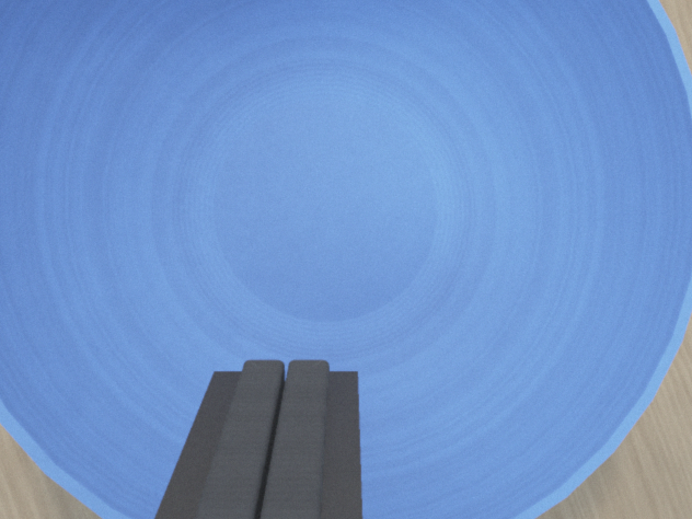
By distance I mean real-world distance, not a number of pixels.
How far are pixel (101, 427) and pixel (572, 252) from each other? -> My estimate is 149 mm.
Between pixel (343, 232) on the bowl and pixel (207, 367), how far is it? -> About 65 mm apart.
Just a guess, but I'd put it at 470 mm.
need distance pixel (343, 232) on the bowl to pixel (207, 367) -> It's about 65 mm.
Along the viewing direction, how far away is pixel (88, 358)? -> 149 mm, roughly.
